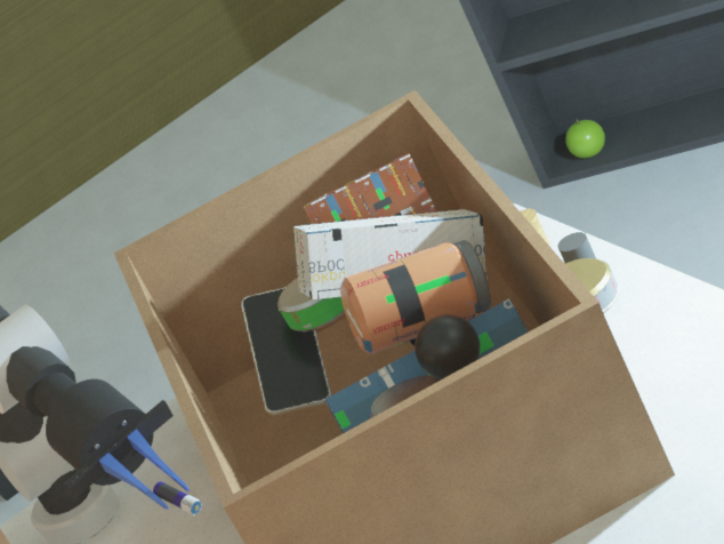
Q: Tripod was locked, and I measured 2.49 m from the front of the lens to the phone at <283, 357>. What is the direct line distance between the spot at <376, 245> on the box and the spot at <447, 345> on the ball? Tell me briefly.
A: 0.18 m
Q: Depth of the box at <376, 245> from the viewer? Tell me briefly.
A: That's 2.35 m.
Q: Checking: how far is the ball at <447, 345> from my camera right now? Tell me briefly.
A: The camera is 2.23 m from the ball at <447, 345>.
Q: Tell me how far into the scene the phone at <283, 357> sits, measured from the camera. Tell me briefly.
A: According to the information above, 2.49 m.
